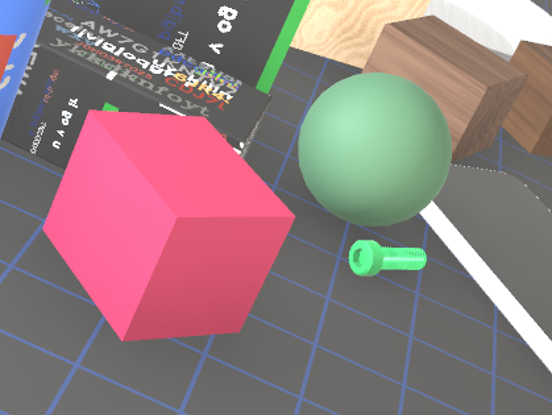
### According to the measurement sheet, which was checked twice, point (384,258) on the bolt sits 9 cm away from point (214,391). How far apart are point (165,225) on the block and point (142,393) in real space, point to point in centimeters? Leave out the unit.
3.7

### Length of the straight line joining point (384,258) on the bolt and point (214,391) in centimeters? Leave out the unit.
9

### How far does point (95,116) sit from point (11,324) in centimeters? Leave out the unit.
5.3

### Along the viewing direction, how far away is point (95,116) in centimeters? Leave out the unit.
31.4

